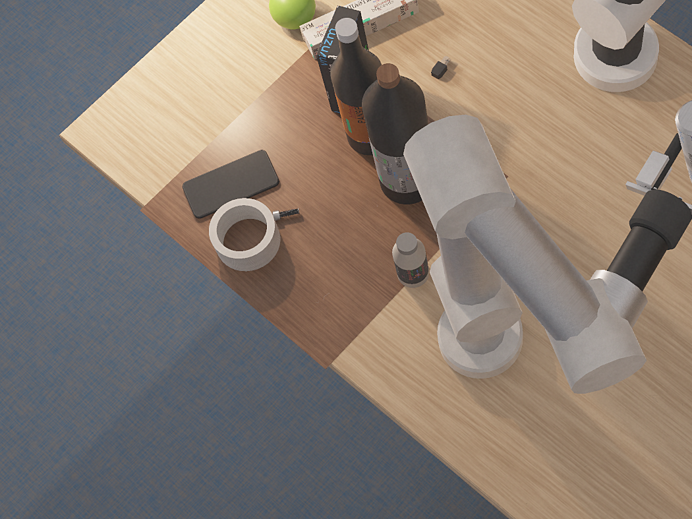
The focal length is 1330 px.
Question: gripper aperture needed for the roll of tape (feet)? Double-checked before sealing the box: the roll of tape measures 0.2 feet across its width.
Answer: 0.2 feet wide.

